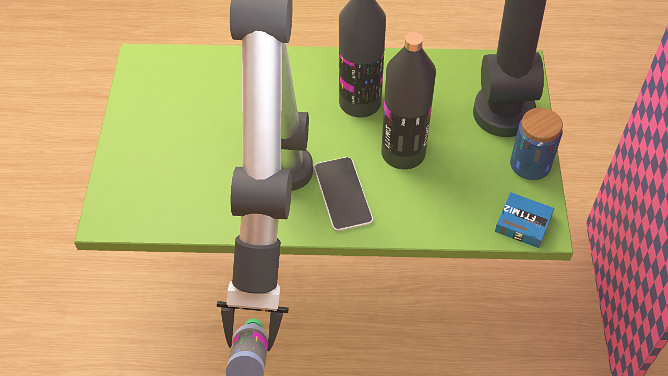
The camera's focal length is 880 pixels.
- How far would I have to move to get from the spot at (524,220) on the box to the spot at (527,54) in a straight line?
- It comes to 0.3 m.
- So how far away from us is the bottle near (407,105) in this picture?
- 1.6 m from the camera.
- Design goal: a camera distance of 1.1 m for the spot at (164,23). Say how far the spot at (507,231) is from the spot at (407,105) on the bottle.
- About 0.3 m.
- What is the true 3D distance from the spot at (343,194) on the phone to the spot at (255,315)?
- Around 0.7 m, point to point.
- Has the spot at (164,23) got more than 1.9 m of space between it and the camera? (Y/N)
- Y
